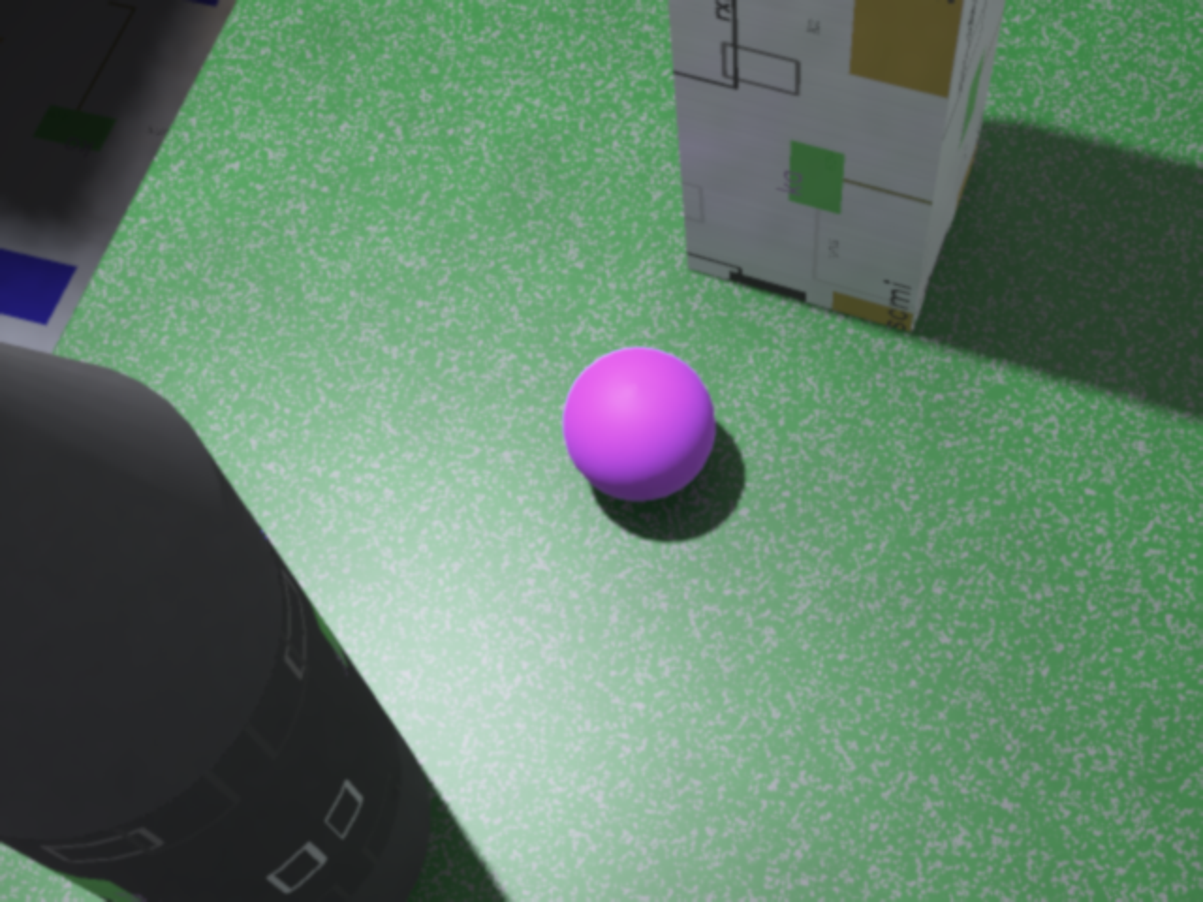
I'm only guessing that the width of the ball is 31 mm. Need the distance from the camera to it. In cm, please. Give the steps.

True size: about 4.2 cm
Edge pixels: (585, 478), (693, 370)
Size in the image = sqrt((693 - 585)^2 + (478 - 370)^2) = 153 px
Focal length: about 1620 px
Depth = focal length * true size / size in the image = 1620 * 4.2 / 153 = 44.5 cm
